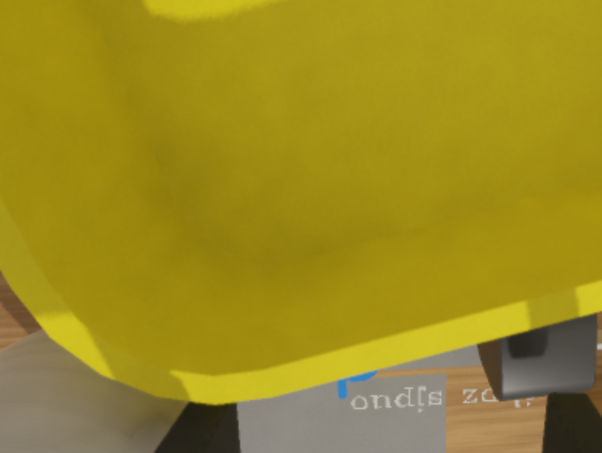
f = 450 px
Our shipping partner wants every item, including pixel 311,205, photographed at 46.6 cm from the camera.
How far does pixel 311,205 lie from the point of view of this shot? 12.1 cm
